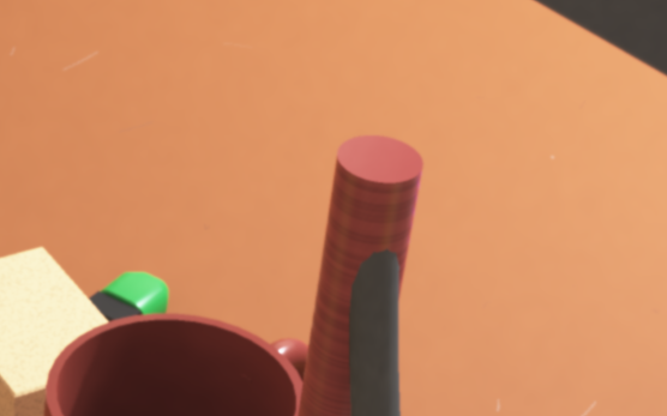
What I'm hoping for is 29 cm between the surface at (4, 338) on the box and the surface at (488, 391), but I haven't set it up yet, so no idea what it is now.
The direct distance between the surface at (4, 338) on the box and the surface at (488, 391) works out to 18 cm.
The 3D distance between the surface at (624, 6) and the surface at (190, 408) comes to 238 cm.
